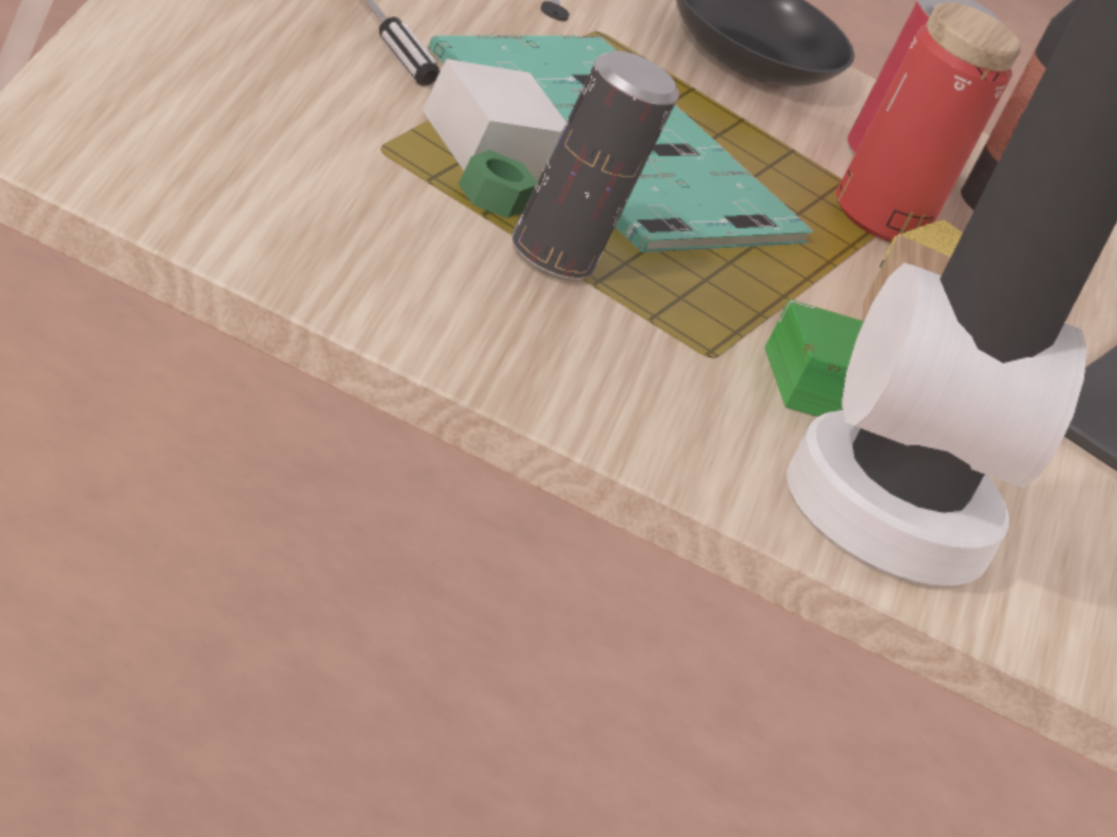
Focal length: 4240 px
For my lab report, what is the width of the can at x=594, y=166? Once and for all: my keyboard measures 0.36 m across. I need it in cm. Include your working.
Depth ≈ 248.4 cm
Edges: (555, 147), (634, 185)
Size in the image = √((634 − 555)² + (185 − 147)²) = 88 px
Real size = depth × size in the image ÷ focal length = 248.4 × 88 ÷ 4240 = 5.2 cm
